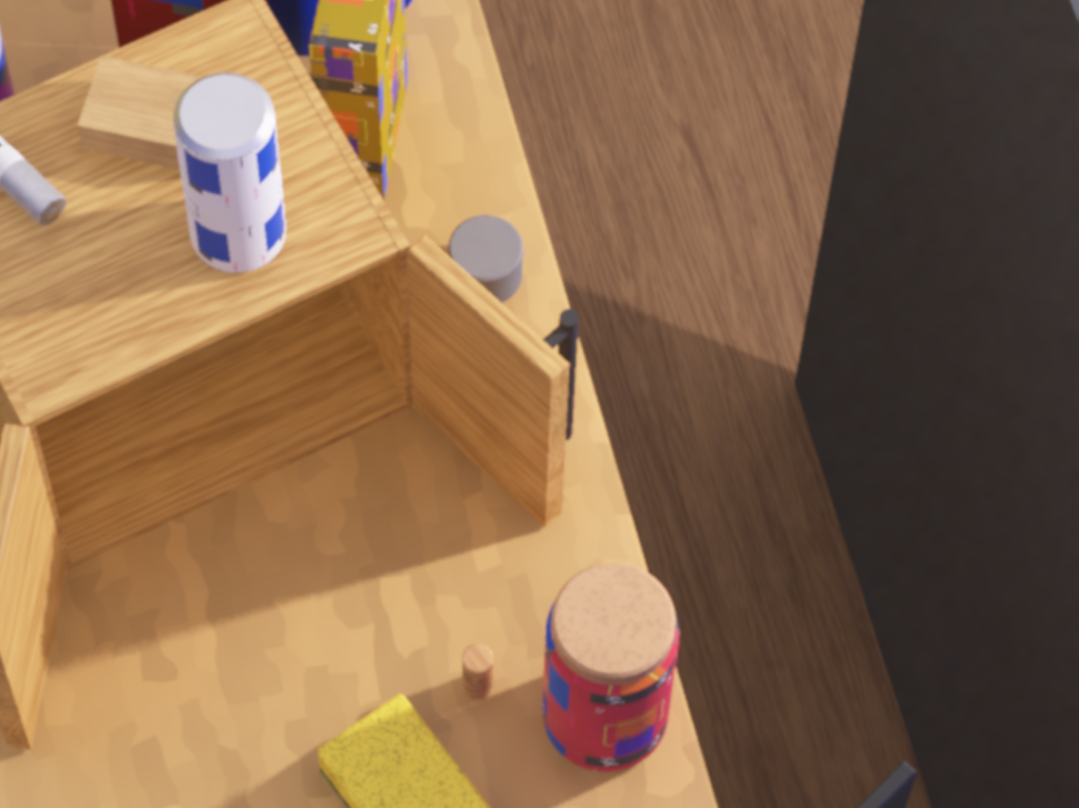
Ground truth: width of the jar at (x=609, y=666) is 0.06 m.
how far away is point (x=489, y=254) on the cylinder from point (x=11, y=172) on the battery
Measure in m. approx. 0.28 m
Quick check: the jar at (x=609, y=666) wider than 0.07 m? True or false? false
